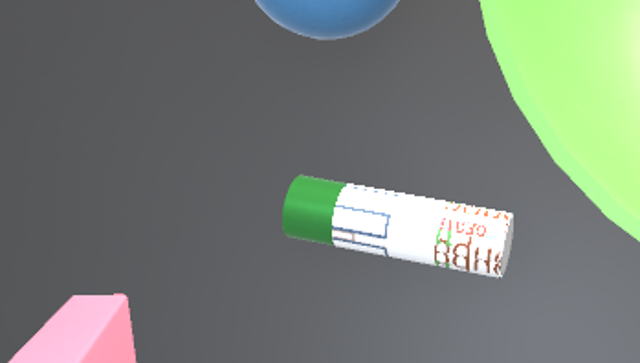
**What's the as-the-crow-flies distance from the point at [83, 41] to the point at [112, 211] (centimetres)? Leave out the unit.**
4.7

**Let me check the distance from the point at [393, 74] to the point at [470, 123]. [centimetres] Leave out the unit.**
2.3

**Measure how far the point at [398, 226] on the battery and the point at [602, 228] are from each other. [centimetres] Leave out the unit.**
4.6

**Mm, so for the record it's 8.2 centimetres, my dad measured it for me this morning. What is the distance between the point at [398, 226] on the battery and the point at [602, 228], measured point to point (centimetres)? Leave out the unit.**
8.2

